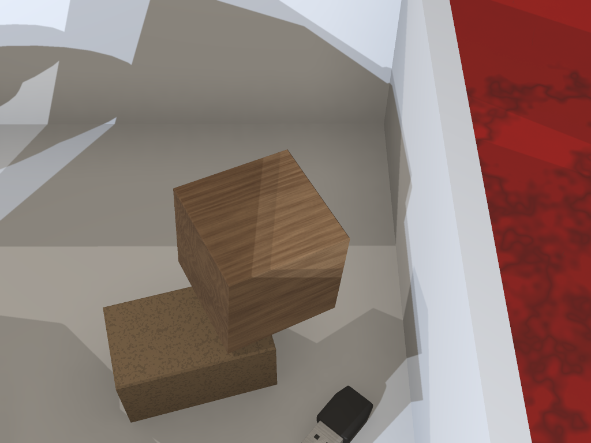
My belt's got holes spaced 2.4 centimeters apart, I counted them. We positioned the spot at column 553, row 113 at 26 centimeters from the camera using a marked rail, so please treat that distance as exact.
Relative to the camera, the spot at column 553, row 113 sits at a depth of 26 centimeters.
